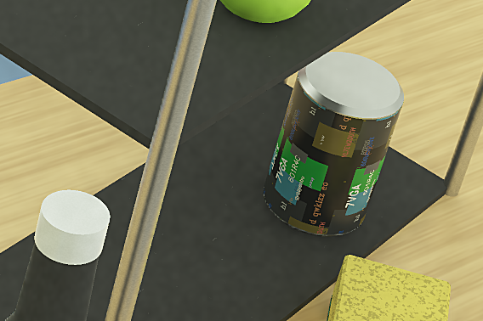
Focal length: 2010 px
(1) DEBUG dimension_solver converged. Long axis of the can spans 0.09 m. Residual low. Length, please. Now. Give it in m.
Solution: 0.09 m.
